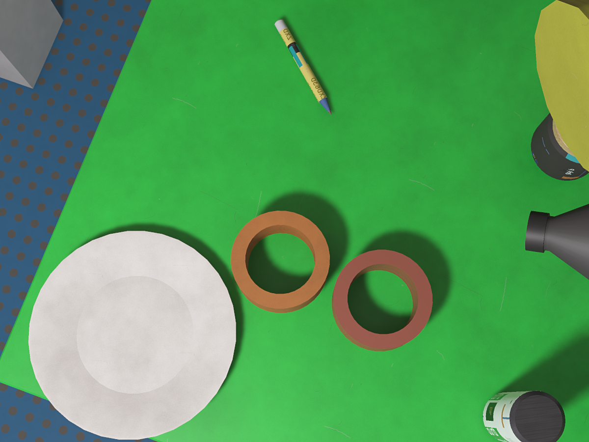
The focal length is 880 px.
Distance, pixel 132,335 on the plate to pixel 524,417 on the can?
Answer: Just about 42.9 cm.
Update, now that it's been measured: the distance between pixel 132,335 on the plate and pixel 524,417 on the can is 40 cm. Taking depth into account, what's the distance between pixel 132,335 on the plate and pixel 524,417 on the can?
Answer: It comes to 40 cm.
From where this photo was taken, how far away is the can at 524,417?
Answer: The depth is 77.5 cm.
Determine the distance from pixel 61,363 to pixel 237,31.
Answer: I get 40.8 cm.
